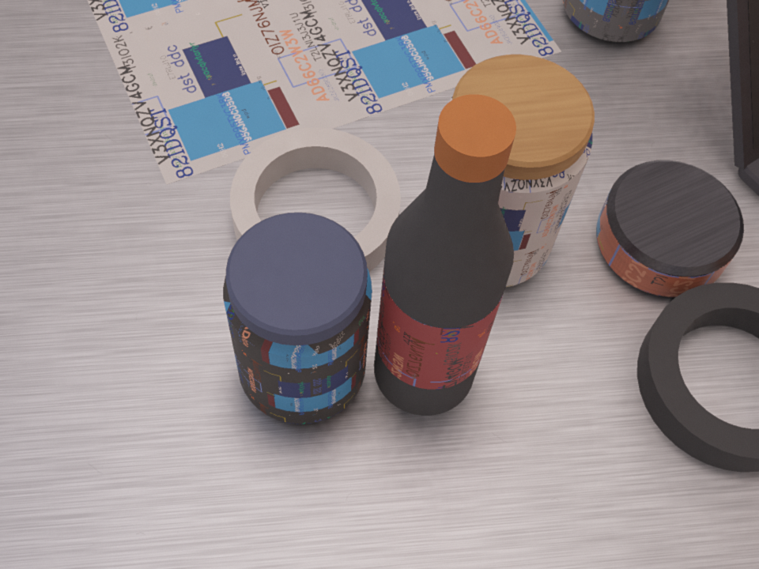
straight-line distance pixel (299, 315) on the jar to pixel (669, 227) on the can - 0.26 m.
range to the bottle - 0.42 m.
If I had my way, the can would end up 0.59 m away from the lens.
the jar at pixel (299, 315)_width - 0.07 m.
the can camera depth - 0.58 m.
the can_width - 0.08 m.
